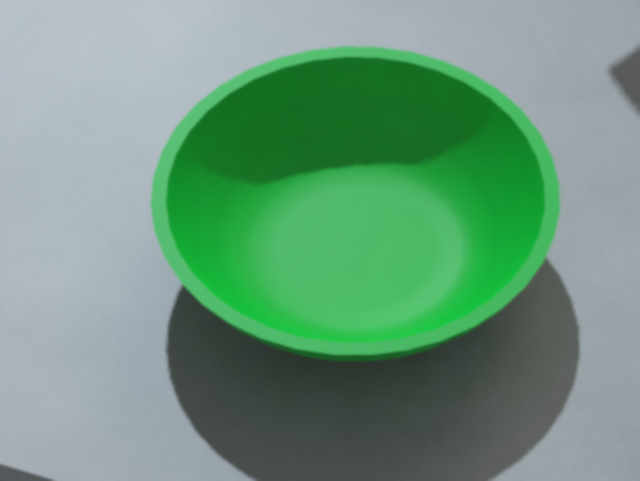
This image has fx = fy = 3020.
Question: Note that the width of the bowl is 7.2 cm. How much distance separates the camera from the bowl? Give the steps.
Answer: Real size = 7.2 cm (your figure)
Endpoints: (150, 203), (559, 203)
Size in pixels = 559 - 150 = 409 px
Depth = focal length · real size / size in pixels = 3020 · 7.2 / 409 = 53.2 cm
